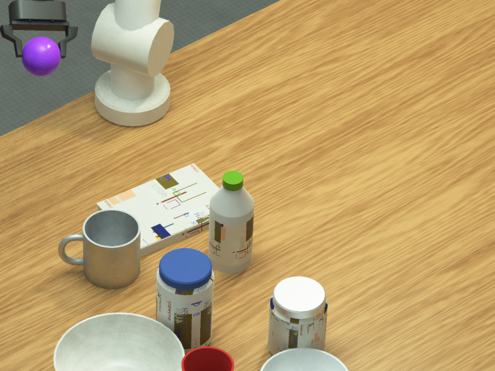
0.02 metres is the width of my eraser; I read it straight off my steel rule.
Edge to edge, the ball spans 0.05 metres.
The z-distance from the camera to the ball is 3.69 metres.
